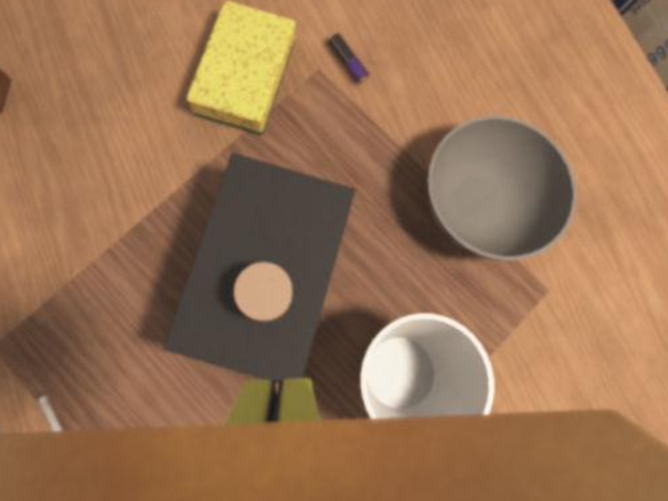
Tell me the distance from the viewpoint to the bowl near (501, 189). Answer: 42 cm
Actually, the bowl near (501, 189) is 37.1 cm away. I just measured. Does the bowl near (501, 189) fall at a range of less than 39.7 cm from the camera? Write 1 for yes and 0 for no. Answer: 1
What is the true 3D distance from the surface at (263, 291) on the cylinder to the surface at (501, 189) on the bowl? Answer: 22 cm
